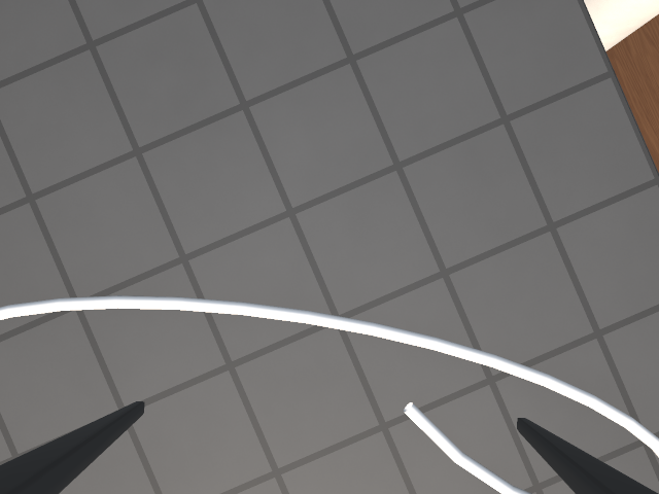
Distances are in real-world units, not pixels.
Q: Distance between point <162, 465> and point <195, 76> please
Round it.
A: 8 inches
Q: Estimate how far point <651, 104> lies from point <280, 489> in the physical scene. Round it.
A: 48 inches
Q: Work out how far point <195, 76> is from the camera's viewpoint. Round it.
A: 10 inches
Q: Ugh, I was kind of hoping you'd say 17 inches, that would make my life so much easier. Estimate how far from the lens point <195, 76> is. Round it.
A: 10 inches
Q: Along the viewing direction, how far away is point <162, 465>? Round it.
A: 10 inches
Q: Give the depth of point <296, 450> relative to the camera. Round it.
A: 10 inches
